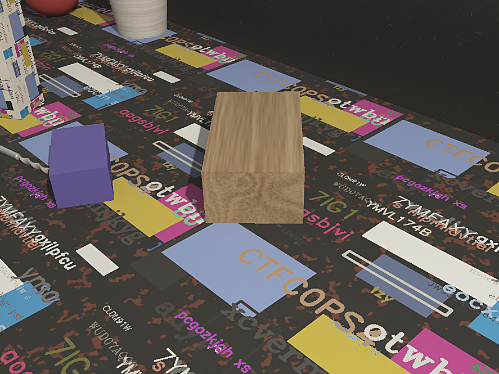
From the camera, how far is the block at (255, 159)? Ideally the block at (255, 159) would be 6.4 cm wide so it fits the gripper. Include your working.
Real size ≈ 6.0 cm
Edge pixels: (204, 157), (303, 157)
Size in pixels = 303 - 204 = 99 px
Focal length ≈ 590 px
Distance = focal length * real size / size in pixels = 590 * 6.0 / 99 = 35.8 cm
